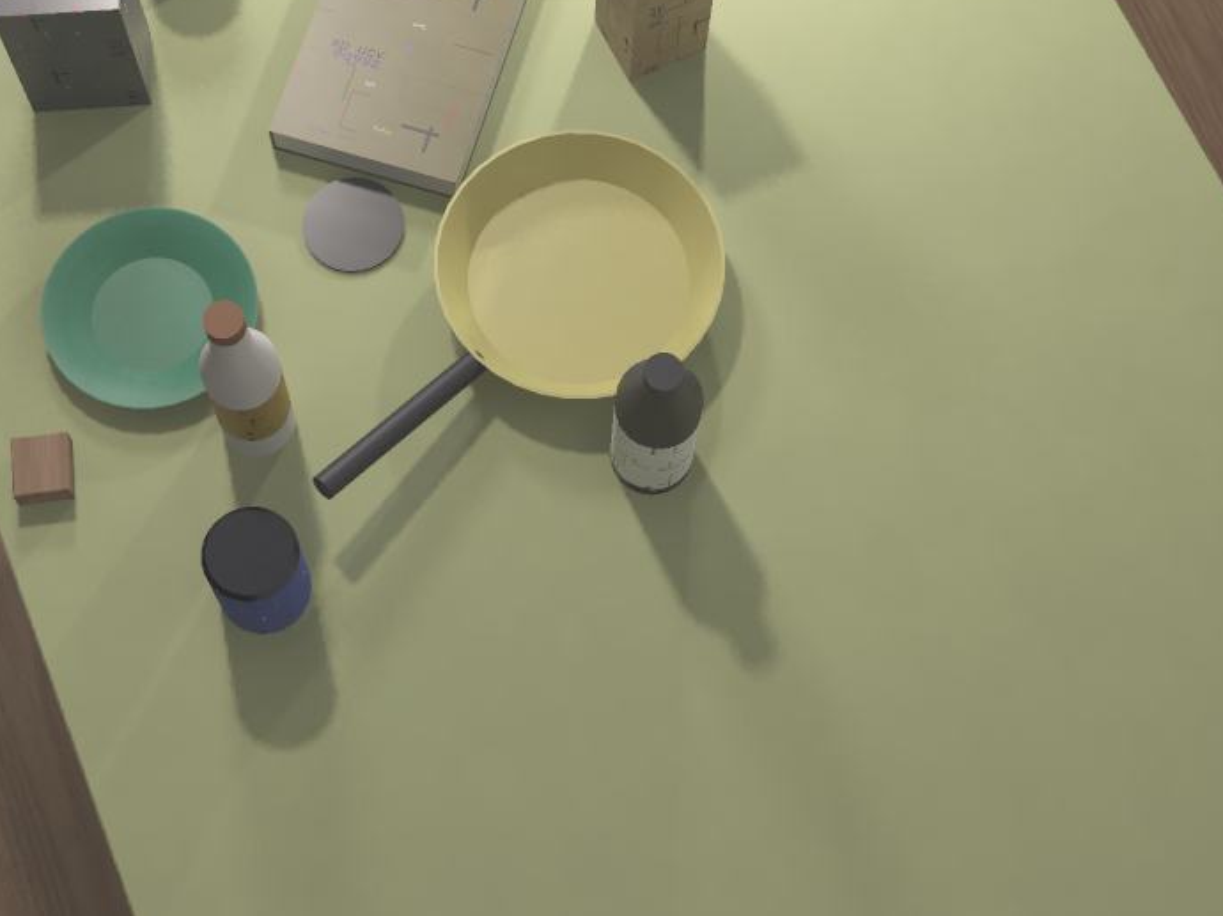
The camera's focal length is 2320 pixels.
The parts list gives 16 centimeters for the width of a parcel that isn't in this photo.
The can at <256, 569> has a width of 7 centimeters.
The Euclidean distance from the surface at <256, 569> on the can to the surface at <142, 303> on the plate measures 30 centimeters.
